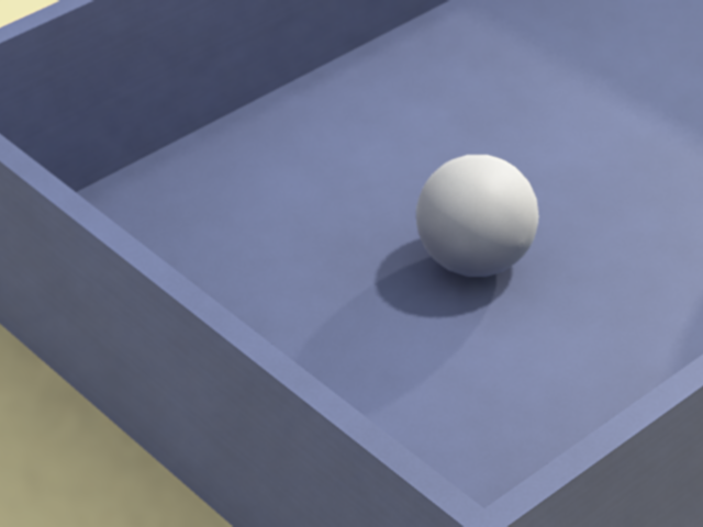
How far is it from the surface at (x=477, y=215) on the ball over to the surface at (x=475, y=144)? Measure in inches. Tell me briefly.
roughly 3.4 in
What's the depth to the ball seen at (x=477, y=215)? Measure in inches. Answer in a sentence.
It's roughly 24.4 in from the lens.
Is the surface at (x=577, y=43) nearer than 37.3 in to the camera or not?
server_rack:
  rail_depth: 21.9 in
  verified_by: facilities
Yes.
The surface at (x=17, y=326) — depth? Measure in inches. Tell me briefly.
Looks like 24.6 in.
